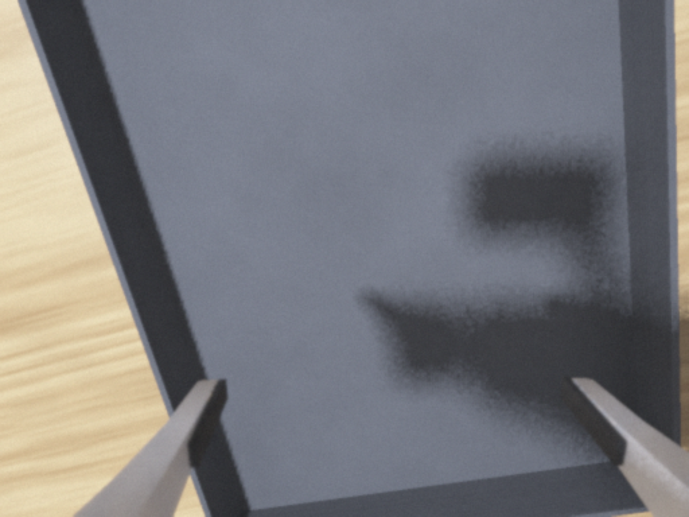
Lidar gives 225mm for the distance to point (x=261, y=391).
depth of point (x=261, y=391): 225mm
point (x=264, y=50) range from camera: 181mm
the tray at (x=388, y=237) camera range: 200mm
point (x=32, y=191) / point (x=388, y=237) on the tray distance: 156mm
